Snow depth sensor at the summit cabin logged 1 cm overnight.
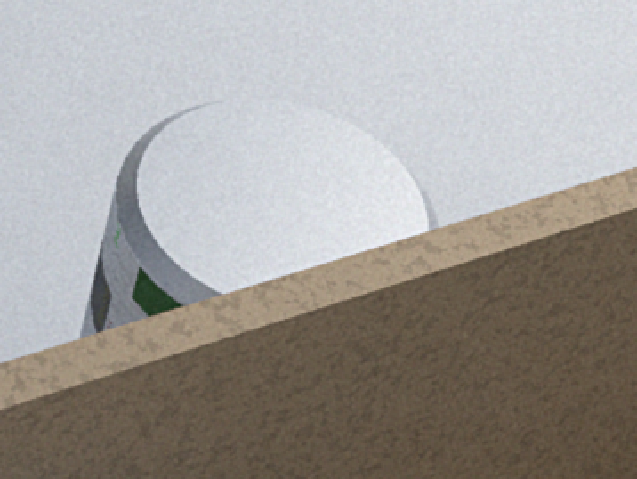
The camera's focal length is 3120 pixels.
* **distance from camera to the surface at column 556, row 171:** 88.2 cm
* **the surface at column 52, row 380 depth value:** 56.1 cm
